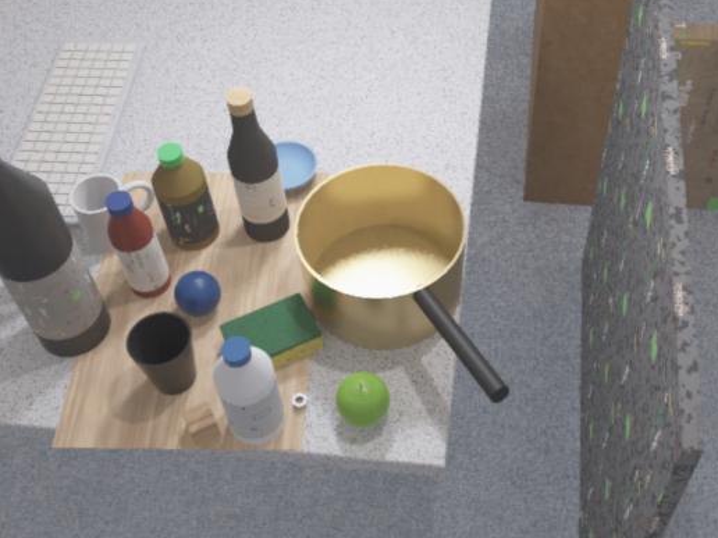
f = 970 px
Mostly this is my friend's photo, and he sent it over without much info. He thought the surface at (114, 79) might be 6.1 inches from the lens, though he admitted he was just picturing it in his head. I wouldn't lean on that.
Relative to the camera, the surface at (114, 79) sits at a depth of 57.2 inches.
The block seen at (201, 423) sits 42.7 inches from the camera.
